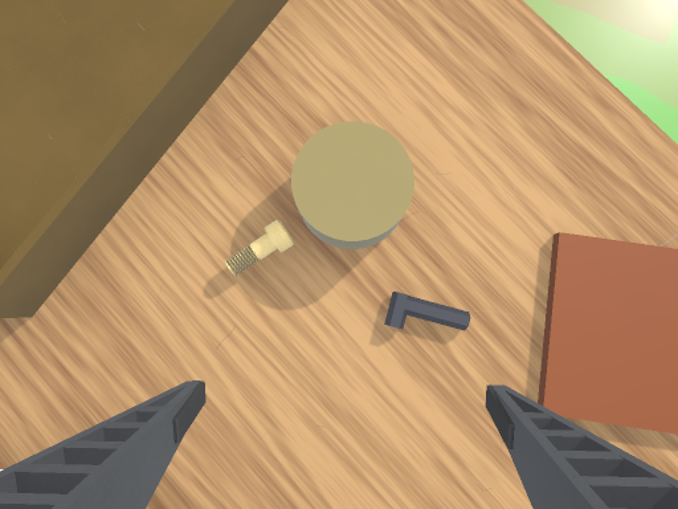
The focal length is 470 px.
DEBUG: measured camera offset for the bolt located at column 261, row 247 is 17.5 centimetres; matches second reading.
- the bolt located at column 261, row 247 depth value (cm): 17.5
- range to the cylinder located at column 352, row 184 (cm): 16.5
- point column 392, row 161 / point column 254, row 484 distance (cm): 13
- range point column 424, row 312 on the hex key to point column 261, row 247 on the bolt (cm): 6.6
